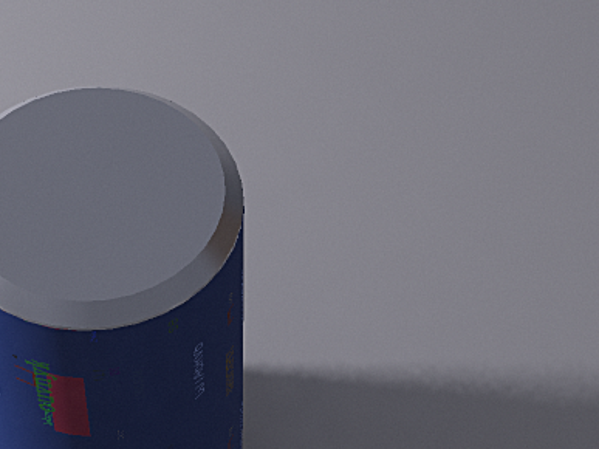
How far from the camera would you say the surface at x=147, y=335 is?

40.2 cm.

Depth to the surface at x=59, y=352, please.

40.3 cm.

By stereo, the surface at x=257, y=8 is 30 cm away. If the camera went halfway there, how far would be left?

15 cm.

